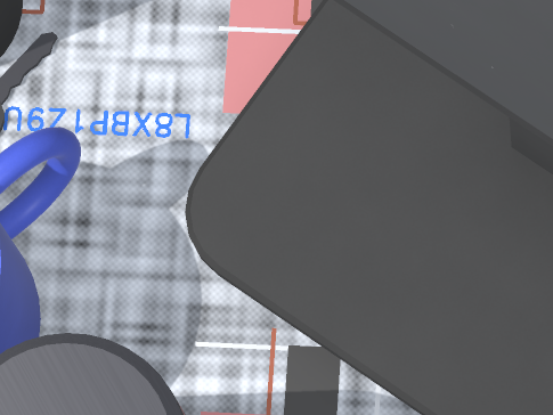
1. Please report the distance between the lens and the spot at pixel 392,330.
Roughly 46.8 in
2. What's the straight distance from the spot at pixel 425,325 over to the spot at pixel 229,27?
Roughly 5 in
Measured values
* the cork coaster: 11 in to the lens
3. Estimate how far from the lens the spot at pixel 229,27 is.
Roughly 48.4 in
